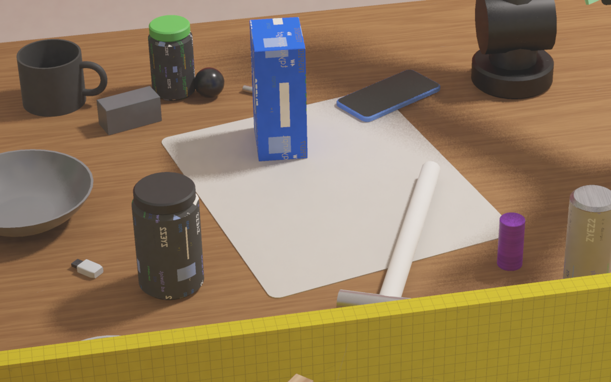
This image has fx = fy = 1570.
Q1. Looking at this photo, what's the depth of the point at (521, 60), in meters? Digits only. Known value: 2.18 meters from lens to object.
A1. 2.18

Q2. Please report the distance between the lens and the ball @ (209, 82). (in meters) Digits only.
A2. 2.18

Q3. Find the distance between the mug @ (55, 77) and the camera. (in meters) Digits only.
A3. 2.14

